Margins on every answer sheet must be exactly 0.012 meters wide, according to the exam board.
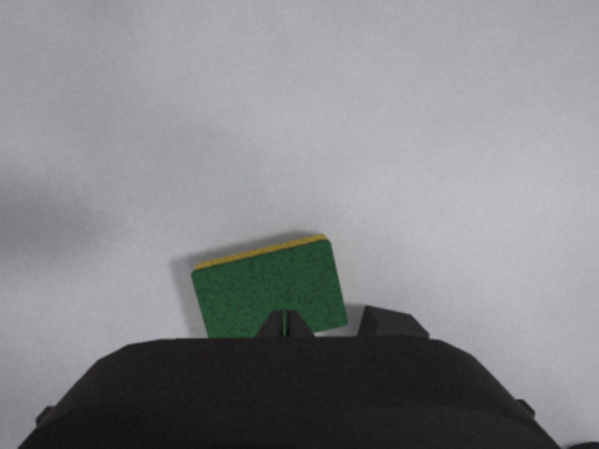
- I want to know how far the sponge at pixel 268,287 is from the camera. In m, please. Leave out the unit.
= 0.286
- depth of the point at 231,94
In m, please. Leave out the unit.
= 0.29
